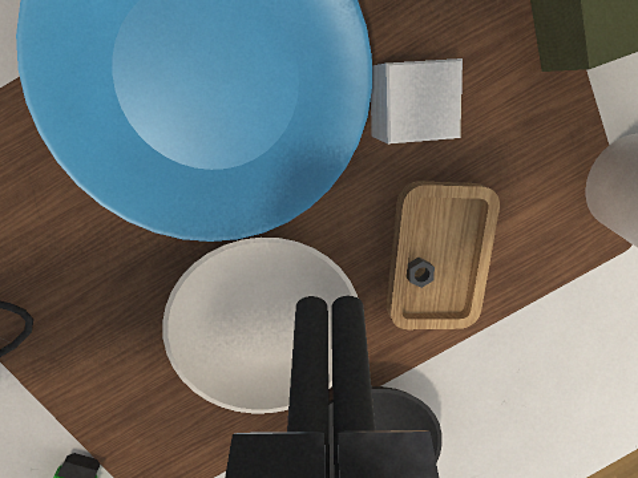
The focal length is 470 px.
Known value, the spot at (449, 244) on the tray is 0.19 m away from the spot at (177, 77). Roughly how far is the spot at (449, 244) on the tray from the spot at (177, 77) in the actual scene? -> 0.19 m
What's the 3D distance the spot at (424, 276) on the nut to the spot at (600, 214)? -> 0.118 m
